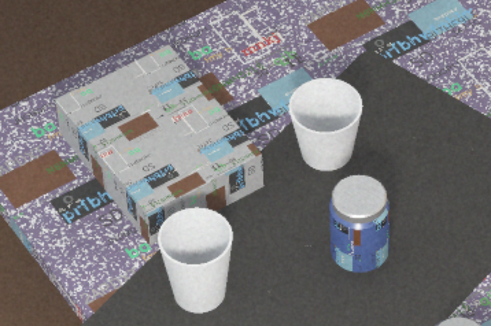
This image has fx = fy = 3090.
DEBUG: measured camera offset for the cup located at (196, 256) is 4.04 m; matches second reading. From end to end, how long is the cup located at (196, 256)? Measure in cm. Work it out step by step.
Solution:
Depth = 404.0 cm (given)
Edges: (195, 208), (195, 311)
Size in the image = 311 - 208 = 103 px
Physical size = depth * size in the image / focal length = 404.0 * 103 / 3090 = 13.5 cm
